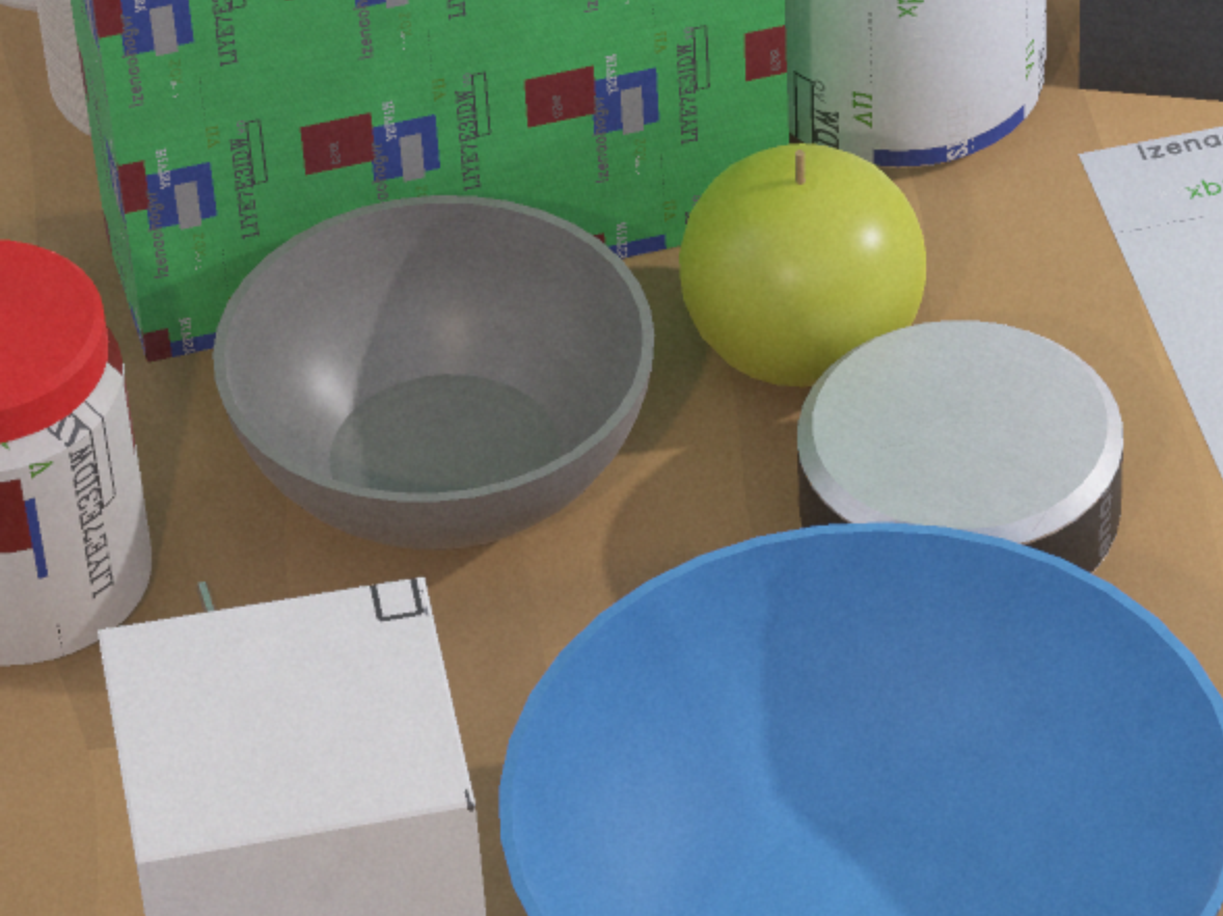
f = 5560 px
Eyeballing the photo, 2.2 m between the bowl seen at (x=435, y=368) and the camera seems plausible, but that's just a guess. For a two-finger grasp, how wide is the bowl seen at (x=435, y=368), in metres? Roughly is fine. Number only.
0.1
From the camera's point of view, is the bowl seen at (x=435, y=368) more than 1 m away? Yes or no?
yes
